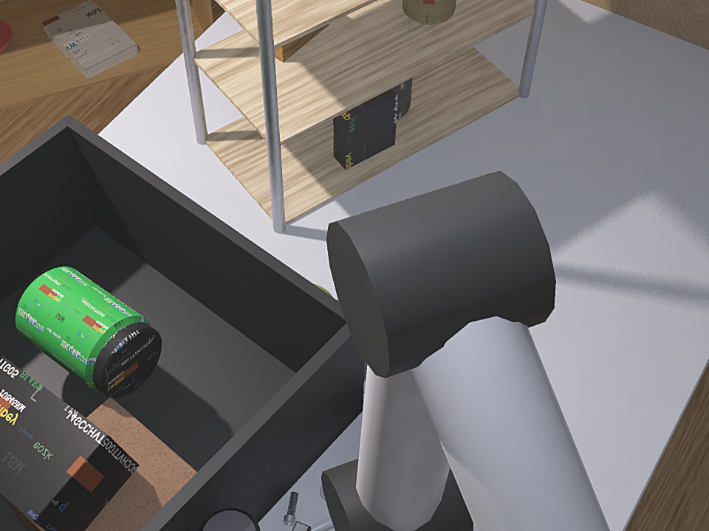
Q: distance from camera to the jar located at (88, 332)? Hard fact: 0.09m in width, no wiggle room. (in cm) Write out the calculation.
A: Real size = 9.0 cm, as given
Endpoints: (63, 367), (113, 295)
Apparent size = sqrt((113 - 63)^2 + (367 - 295)^2) = 88 px
Focal length ≈ 1100 px
Distance = focal length * real size / apparent size = 1100 * 9.0 / 88 = 112.5 cm
